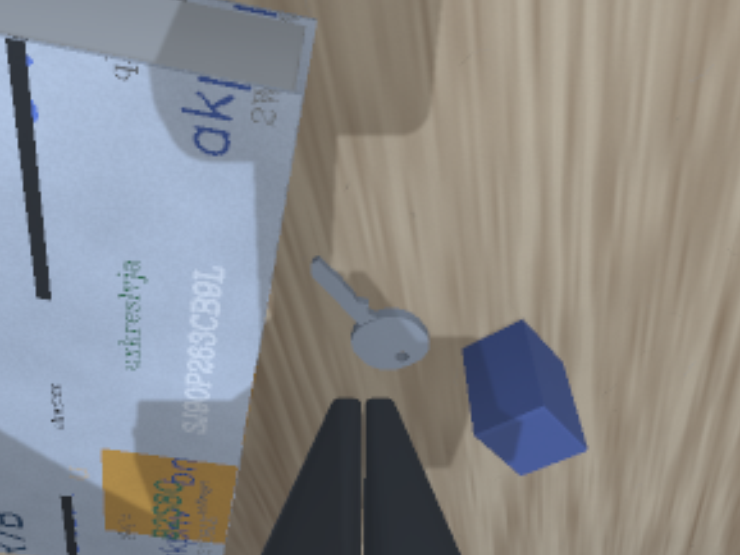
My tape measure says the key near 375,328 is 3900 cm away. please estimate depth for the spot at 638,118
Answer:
13.9 cm.
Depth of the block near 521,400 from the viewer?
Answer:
16.5 cm.
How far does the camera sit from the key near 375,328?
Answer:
It looks closer to 18 cm, so I'd double-check that 3900 cm.
